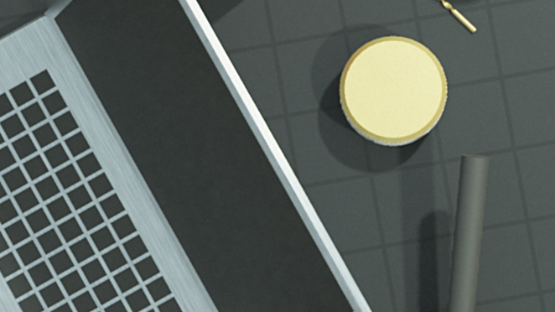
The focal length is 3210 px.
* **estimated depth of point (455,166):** 257 cm
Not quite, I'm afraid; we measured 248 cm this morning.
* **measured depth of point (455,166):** 248 cm
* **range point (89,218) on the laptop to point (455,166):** 29 cm
